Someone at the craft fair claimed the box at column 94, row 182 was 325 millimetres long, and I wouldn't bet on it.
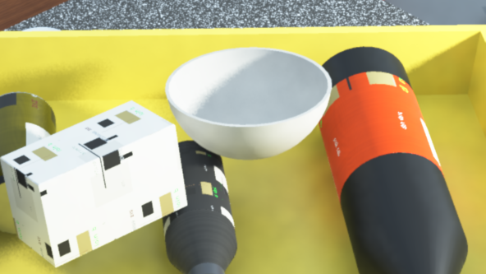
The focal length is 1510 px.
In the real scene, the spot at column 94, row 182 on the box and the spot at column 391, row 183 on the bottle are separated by 238 millimetres, point to point.
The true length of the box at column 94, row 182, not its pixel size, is 143 millimetres.
